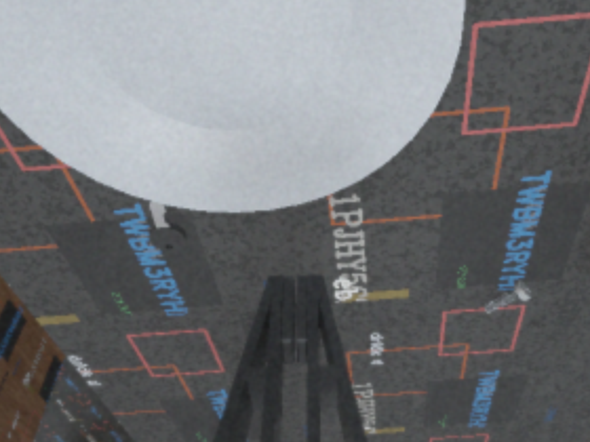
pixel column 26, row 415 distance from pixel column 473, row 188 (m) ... 0.927
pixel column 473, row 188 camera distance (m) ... 0.26
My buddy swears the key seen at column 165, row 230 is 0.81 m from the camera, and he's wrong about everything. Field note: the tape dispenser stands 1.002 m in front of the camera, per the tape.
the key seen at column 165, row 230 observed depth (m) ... 0.282
